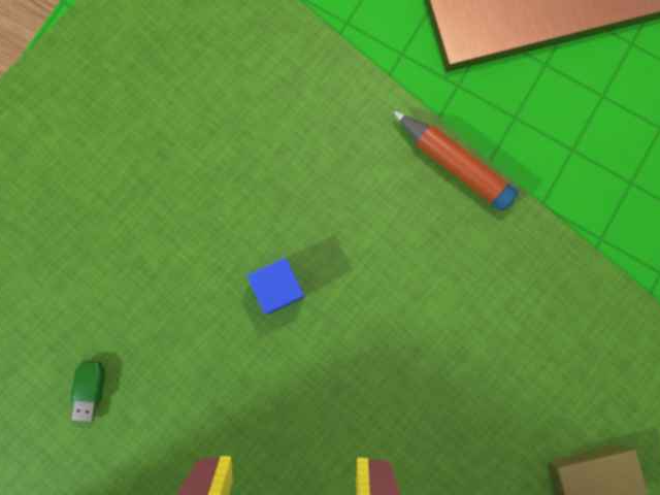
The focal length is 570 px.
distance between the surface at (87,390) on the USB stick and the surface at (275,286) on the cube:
130 mm
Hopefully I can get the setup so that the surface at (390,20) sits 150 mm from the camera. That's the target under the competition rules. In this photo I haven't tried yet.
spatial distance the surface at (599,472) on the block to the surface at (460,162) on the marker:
200 mm
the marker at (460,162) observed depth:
355 mm
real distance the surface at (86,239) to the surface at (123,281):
36 mm
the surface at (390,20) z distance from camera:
387 mm
